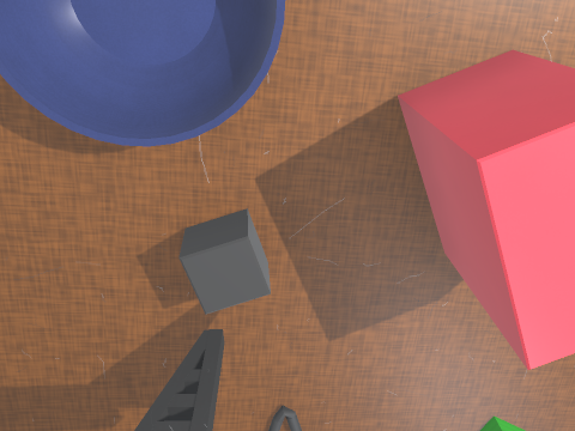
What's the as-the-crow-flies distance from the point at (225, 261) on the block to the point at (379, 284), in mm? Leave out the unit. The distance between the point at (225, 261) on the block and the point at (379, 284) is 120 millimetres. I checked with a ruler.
120

